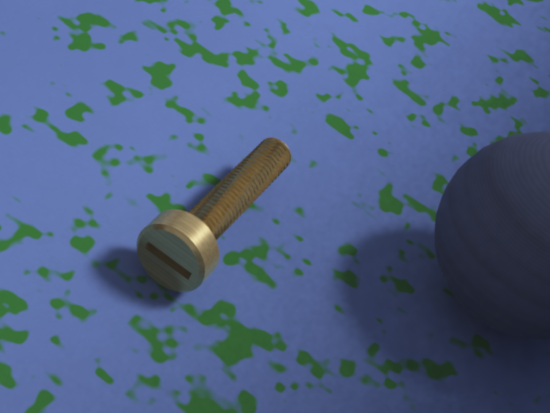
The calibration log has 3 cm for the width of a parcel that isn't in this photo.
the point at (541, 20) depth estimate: 35.7 cm
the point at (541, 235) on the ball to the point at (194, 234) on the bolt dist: 6.6 cm
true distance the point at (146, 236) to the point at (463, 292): 6.6 cm
